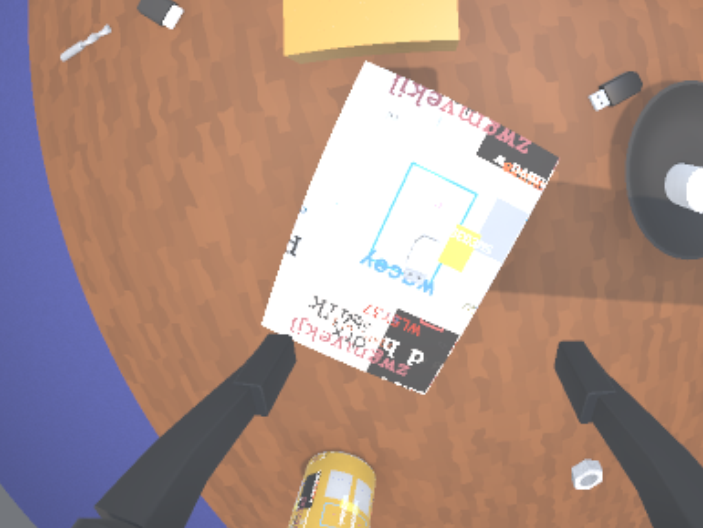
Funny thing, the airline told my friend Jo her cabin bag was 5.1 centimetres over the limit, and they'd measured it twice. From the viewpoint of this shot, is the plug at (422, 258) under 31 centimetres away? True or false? true
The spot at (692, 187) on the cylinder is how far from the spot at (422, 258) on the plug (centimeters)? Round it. 20 centimetres
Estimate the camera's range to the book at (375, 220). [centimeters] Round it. 25 centimetres
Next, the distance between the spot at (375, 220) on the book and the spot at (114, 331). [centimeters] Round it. 32 centimetres
